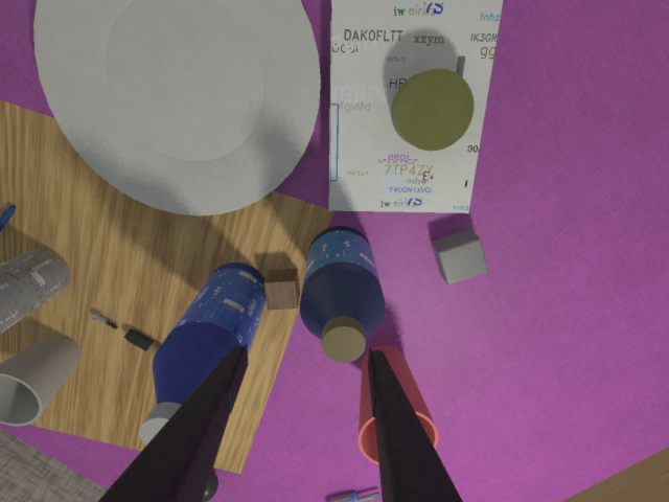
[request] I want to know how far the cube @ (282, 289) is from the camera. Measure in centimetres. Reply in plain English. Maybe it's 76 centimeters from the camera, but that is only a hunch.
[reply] Depth: 37.4 centimeters.
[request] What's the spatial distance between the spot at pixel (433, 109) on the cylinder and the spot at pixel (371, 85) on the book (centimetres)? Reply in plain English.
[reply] They're about 5.8 centimeters apart.
